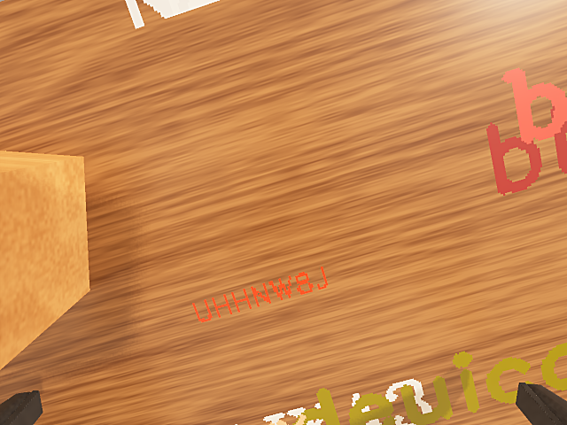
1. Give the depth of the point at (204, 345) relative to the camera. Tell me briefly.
99 mm or so.
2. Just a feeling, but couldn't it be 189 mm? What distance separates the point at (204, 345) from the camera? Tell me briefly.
99 mm or so.
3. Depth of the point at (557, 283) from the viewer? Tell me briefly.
It's 95 mm away.
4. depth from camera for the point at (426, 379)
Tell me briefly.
Roughly 101 mm from the viewpoint.
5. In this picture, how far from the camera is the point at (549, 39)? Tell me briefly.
That's 83 mm.
